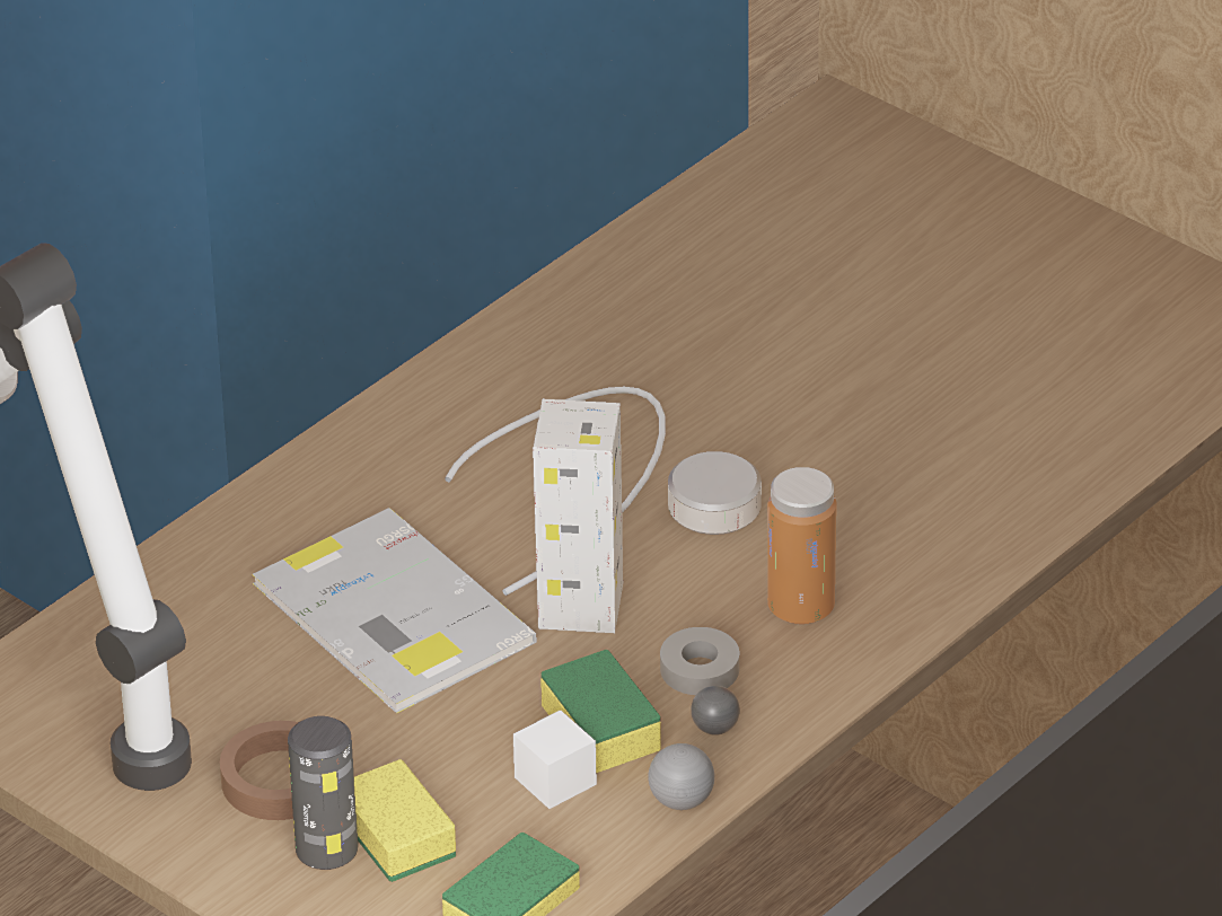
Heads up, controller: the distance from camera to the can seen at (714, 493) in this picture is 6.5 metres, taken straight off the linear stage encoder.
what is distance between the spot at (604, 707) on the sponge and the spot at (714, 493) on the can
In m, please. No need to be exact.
Around 0.4 metres.

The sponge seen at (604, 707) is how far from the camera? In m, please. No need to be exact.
Around 6.2 metres.

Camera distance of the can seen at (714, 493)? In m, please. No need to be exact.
6.5 metres.

